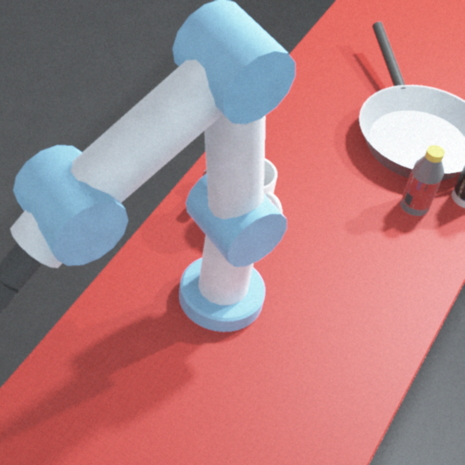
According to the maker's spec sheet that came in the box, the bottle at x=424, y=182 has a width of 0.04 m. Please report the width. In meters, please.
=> 0.04 m
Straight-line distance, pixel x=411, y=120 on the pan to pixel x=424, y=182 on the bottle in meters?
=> approx. 0.21 m
